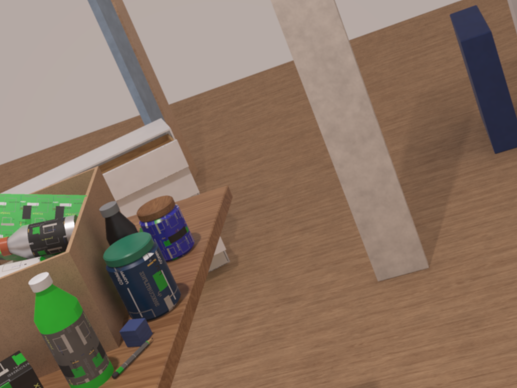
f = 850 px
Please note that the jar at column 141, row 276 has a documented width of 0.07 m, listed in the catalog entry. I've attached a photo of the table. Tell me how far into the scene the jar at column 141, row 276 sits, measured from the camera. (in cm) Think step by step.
Real size = 7.0 cm, as given
Endpoints: (116, 289), (167, 264)
Size in the image = sqrt((167 - 116)^2 + (289 - 264)^2) = 57 px
Depth = focal length * real size / size in the image = 850 * 7.0 / 57 = 104.4 cm
